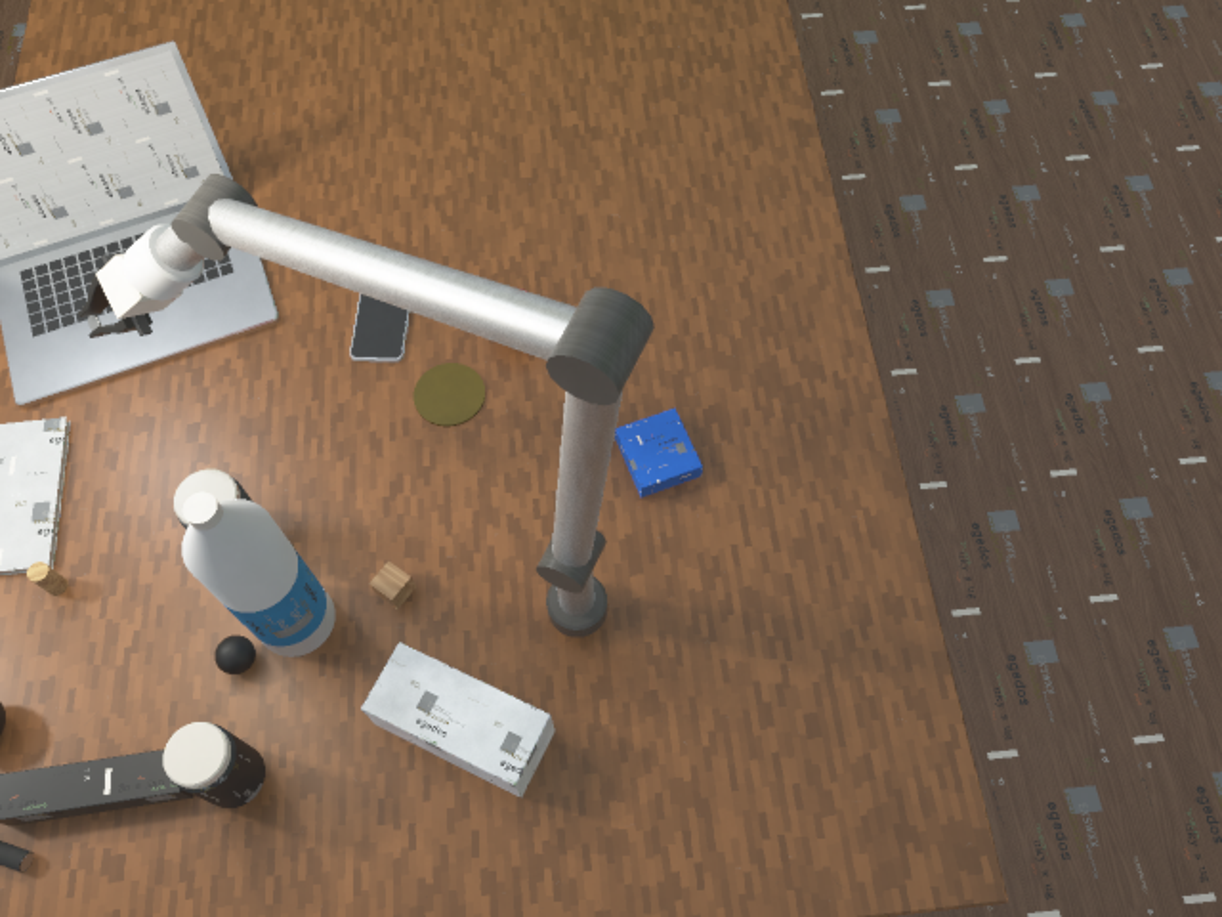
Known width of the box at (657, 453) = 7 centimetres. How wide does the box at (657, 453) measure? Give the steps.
Real span = 7.0 cm, as given
Answer: 7.0 cm
